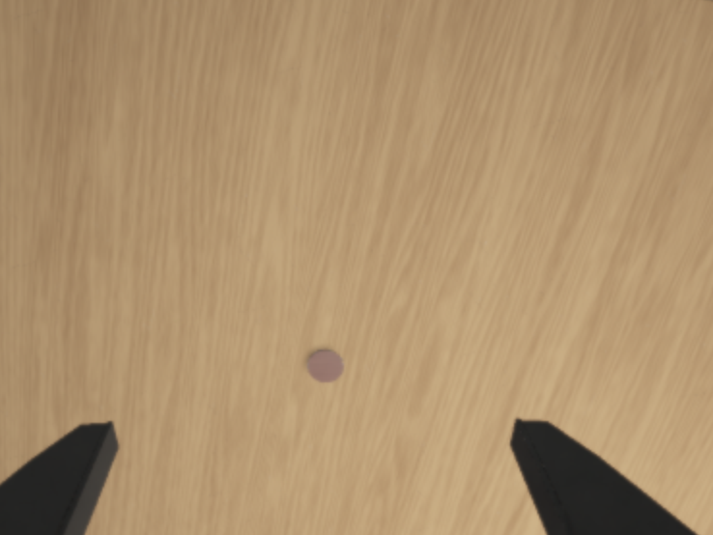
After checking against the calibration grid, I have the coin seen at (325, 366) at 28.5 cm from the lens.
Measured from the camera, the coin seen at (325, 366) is 28.5 cm away.
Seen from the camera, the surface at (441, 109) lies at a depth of 25 cm.
